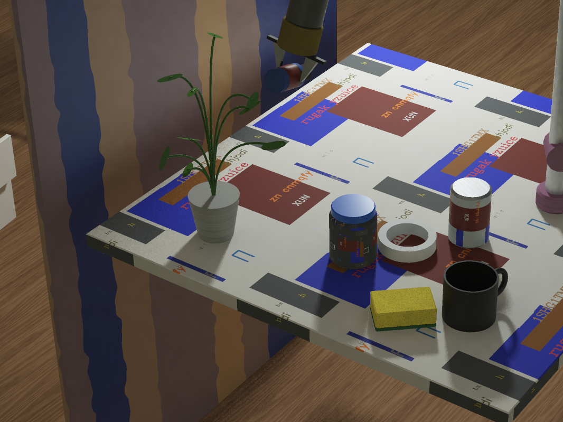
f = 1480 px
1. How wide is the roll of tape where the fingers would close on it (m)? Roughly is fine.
About 0.1 m.
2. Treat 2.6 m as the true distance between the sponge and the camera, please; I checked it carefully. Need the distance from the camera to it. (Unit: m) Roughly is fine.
Based on your figure, 2.6 m.
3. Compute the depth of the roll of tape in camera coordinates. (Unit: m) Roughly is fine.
The camera is 2.8 m from the roll of tape.
